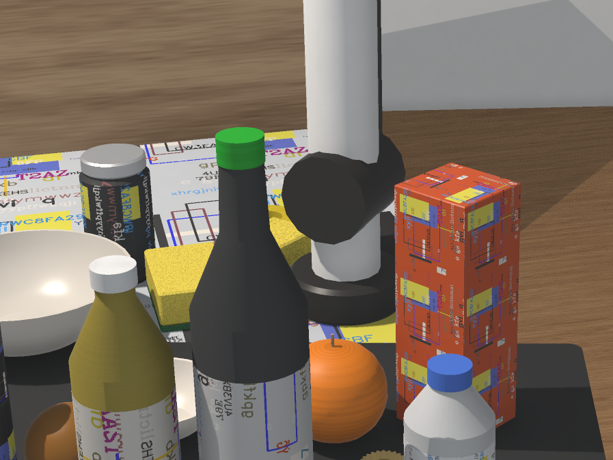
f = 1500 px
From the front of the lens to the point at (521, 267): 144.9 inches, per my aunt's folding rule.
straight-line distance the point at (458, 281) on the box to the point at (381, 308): 10.1 inches
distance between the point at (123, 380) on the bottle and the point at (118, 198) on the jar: 18.7 inches
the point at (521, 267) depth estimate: 144.9 inches
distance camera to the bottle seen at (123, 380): 37.5 inches
